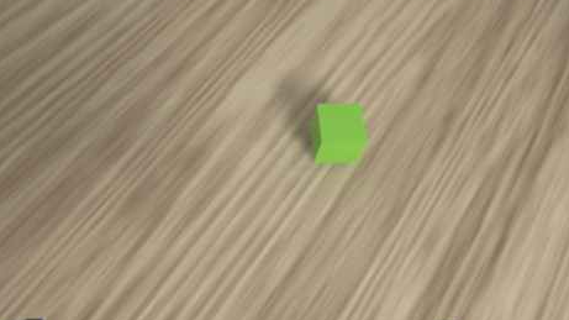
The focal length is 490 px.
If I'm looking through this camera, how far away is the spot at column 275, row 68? Approximately 0.3 m
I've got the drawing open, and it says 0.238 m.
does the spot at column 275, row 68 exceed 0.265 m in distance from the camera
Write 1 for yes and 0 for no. 0
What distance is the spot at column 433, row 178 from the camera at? Approximately 0.221 m
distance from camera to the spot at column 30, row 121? Approximately 0.21 m
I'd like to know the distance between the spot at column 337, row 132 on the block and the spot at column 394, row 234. Approximately 0.049 m
